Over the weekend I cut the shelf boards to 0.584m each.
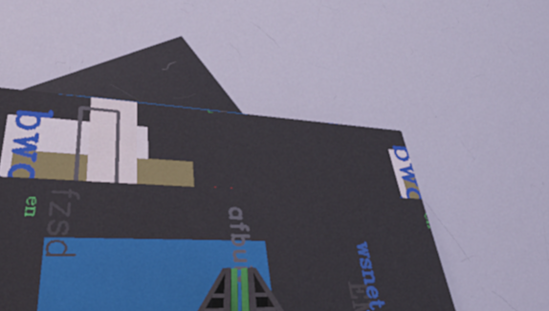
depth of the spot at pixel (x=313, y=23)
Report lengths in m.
About 0.279m from the camera.
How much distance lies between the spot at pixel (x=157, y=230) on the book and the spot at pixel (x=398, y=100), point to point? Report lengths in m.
The distance is about 0.167m.
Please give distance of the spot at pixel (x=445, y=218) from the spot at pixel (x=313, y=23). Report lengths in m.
I get 0.13m.
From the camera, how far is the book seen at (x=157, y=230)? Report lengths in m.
Close to 0.158m.
